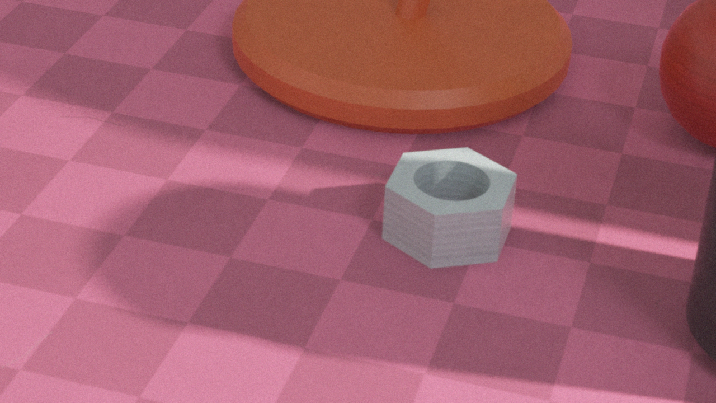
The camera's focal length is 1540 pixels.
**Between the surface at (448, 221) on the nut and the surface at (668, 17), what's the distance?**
About 220mm.

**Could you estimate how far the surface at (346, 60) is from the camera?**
About 569mm.

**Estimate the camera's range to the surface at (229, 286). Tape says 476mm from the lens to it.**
476mm.

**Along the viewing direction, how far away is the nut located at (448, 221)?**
About 480mm.

